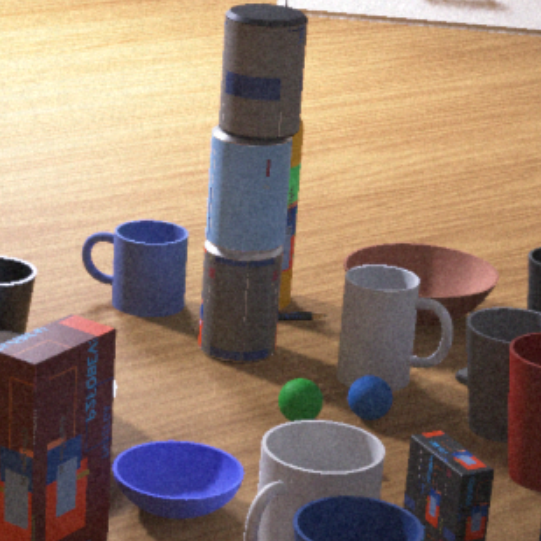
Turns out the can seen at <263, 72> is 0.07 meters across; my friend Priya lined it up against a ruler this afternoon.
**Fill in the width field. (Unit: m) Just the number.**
0.07

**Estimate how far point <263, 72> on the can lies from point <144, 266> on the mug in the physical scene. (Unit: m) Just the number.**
0.28

